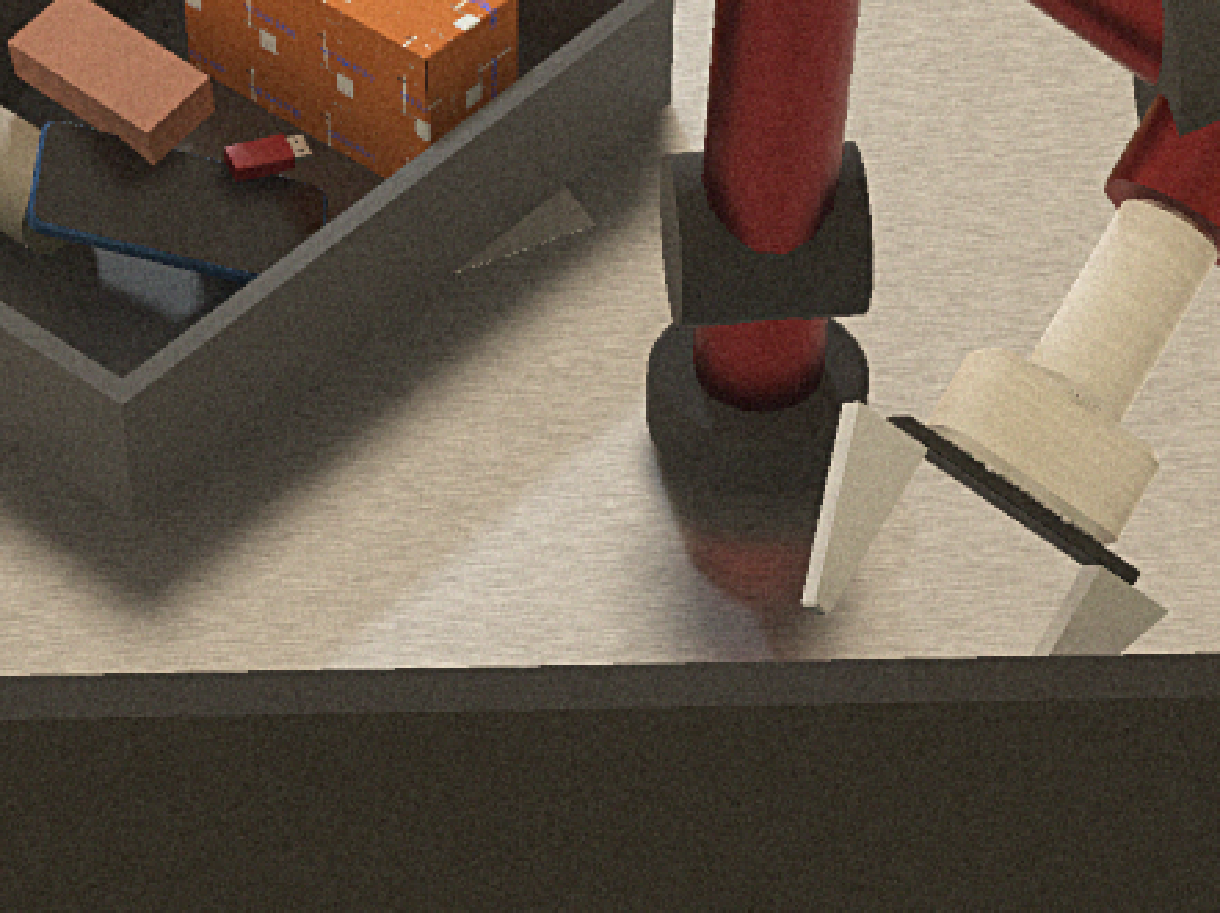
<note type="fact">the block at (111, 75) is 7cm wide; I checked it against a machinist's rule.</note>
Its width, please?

7cm

